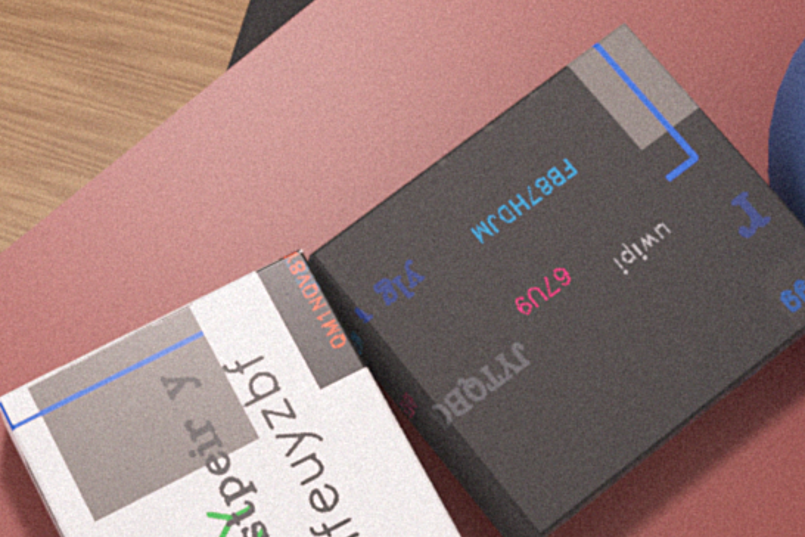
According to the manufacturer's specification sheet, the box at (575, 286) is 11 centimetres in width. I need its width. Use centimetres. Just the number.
11

